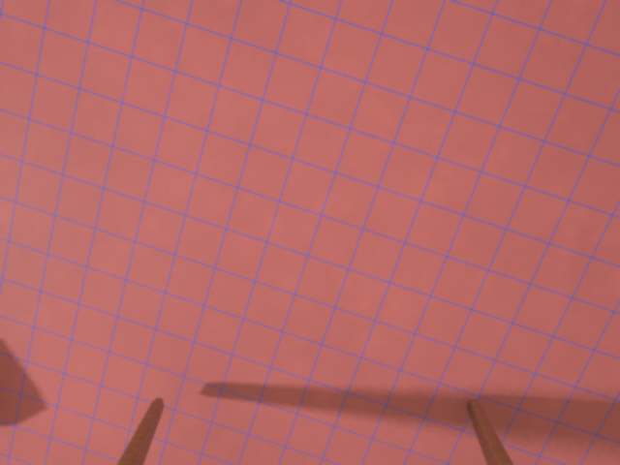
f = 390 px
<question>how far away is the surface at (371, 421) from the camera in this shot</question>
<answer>11.1 cm</answer>
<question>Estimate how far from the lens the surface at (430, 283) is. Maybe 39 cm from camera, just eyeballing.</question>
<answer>10.2 cm</answer>
